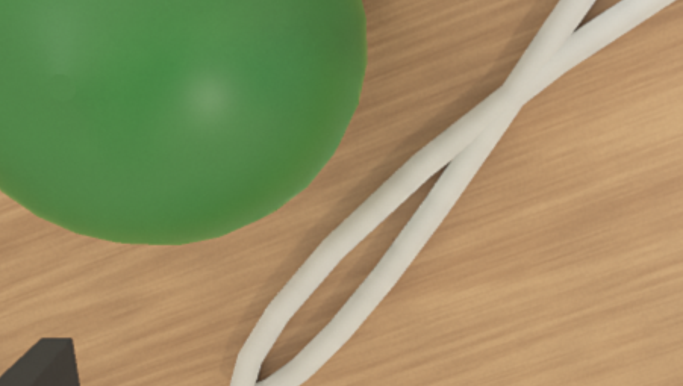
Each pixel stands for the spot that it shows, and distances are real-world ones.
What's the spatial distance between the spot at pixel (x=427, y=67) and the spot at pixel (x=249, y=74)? Approximately 7 centimetres
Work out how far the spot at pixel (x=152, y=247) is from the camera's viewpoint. Approximately 20 centimetres
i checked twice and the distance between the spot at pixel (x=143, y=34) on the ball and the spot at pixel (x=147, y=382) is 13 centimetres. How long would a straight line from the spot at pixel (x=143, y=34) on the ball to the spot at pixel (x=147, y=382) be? 13 centimetres
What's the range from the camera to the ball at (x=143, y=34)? Approximately 10 centimetres
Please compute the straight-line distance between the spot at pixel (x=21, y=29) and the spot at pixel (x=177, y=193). Approximately 3 centimetres
